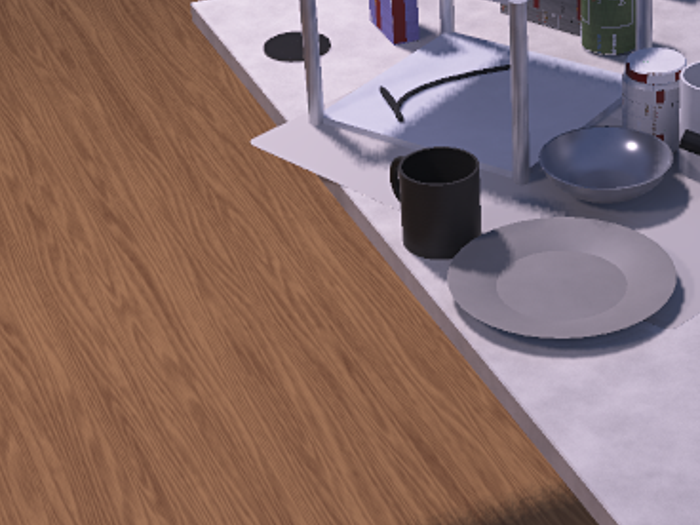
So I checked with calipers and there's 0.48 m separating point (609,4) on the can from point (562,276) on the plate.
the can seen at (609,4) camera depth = 2.11 m
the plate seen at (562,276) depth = 1.75 m
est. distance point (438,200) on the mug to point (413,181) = 0.03 m
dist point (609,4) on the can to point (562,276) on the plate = 0.48 m
